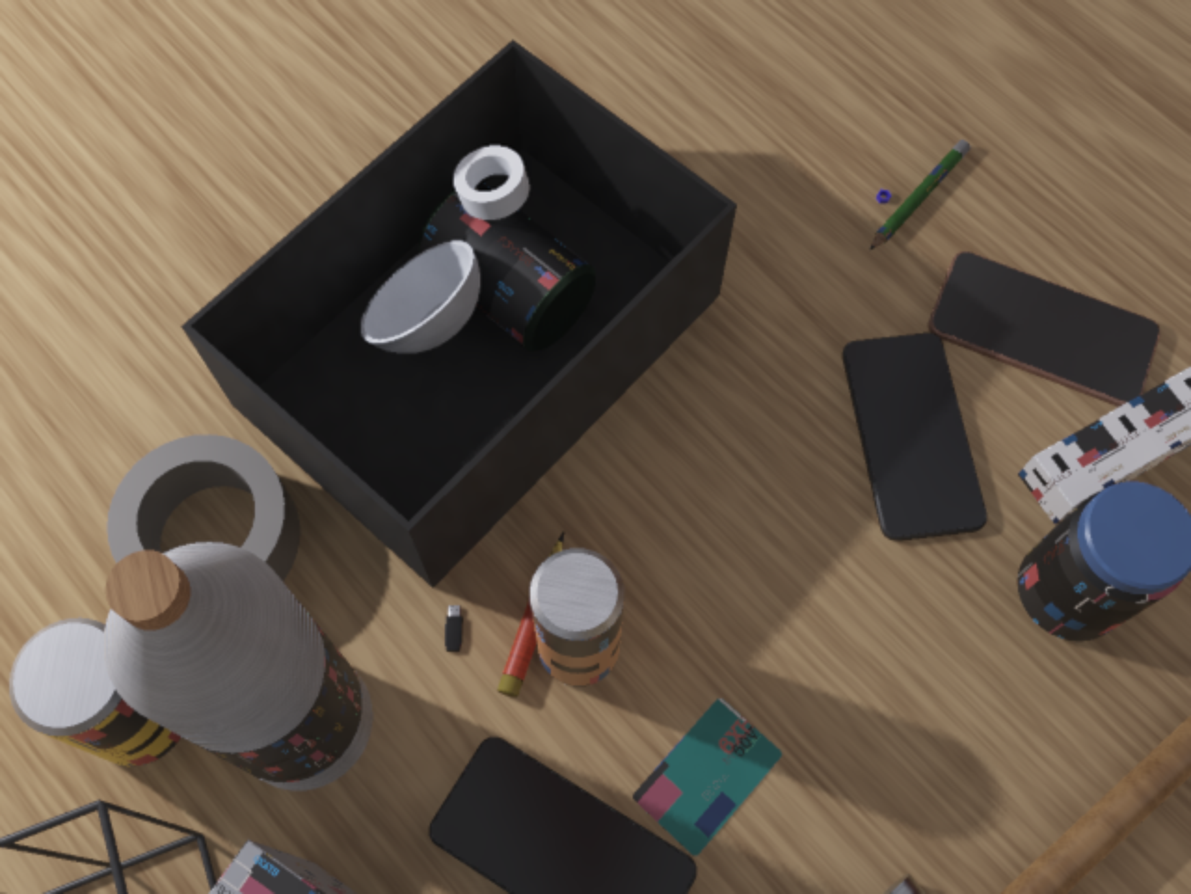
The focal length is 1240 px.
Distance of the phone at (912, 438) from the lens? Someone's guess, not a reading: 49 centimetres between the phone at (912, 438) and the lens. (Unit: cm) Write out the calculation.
Real span ≈ 7.4 cm
Opposite edges: (862, 448), (963, 425)
Apparent span = sqrt((963 - 862)^2 + (448 - 425)^2) = 104 px
Distance = focal length * real span / apparent span = 1240 * 7.4 / 104 = 88.2 cm
